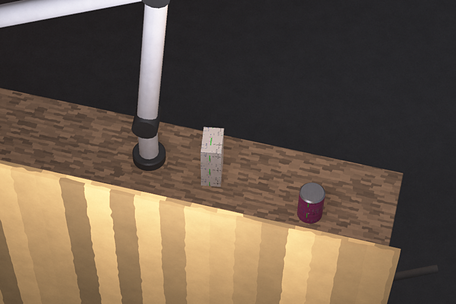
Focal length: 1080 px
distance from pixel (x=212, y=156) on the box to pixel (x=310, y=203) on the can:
31 centimetres
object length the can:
12 centimetres
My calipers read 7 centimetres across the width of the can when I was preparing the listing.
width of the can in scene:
7 centimetres
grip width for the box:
6 centimetres
